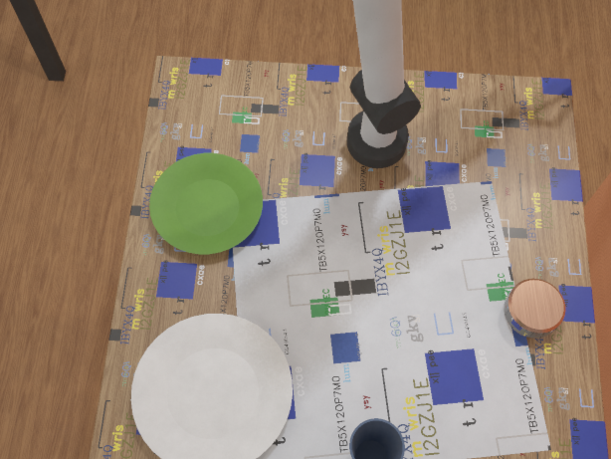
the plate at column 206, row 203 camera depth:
1246 millimetres.
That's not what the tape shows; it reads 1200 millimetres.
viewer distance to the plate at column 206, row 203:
1200 millimetres.
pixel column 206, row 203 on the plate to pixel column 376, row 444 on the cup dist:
439 millimetres.
